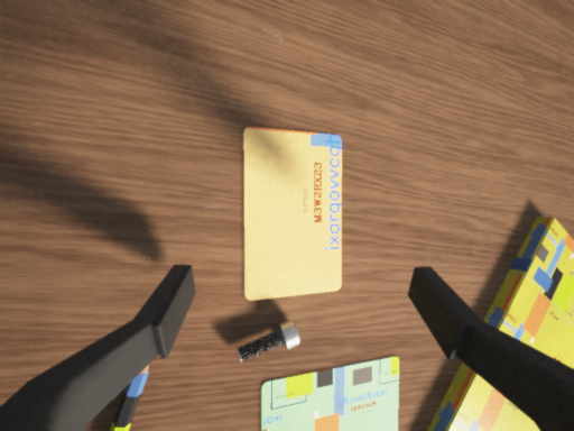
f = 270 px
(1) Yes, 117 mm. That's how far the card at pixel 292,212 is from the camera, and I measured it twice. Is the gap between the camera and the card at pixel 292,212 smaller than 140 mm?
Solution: Yes.
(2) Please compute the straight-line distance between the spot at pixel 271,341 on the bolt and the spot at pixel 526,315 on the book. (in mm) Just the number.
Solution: 152
